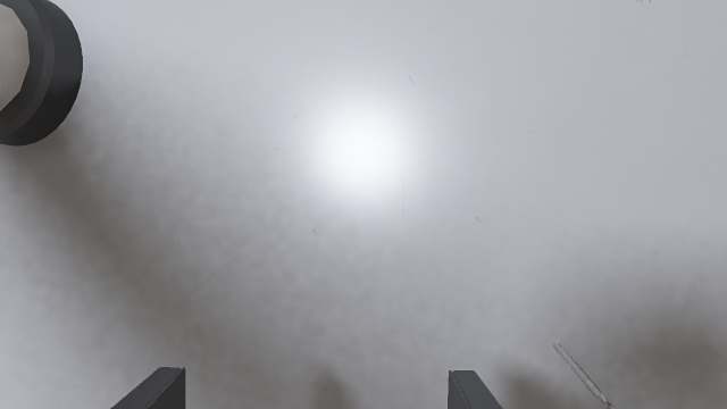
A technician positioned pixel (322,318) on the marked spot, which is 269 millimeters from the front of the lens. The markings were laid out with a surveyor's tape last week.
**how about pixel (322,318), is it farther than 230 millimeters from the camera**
Yes.

